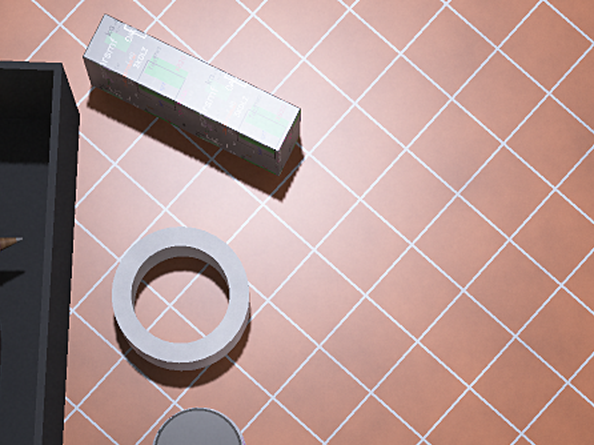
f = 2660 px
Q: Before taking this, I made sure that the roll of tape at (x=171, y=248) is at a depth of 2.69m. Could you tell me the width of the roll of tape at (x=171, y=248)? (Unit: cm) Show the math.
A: Distance from the camera = 269.0 cm (as stated)
Opposite edges: (112, 298), (249, 298)
Size in pixels = 249 − 112 = 137 px
Physical size = distance from the camera × size in pixels / focal length = 269.0 × 137 / 2660 = 13.9 cm
